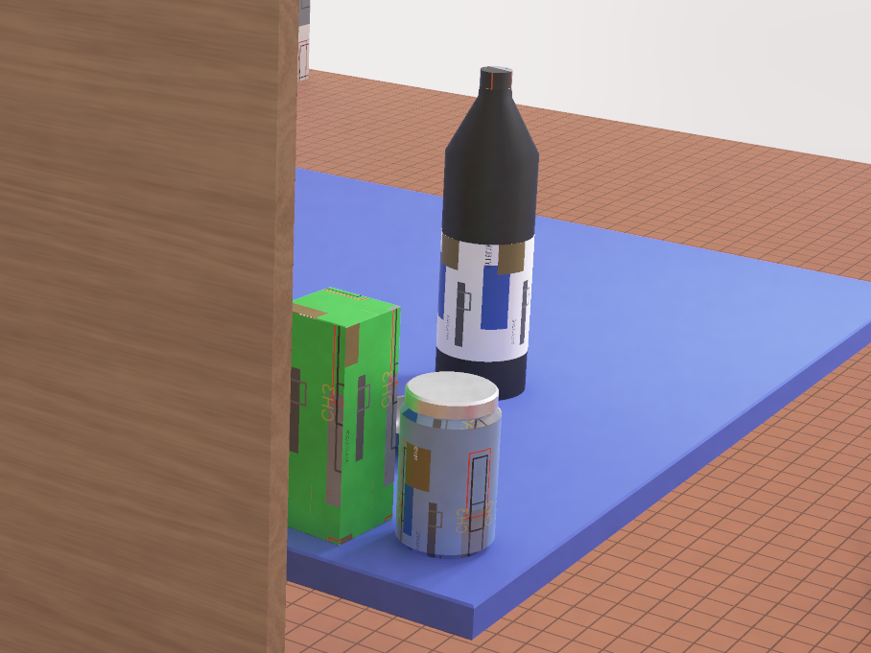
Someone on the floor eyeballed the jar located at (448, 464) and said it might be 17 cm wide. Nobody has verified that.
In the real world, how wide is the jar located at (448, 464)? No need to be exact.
8 cm
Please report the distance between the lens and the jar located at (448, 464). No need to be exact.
163 cm
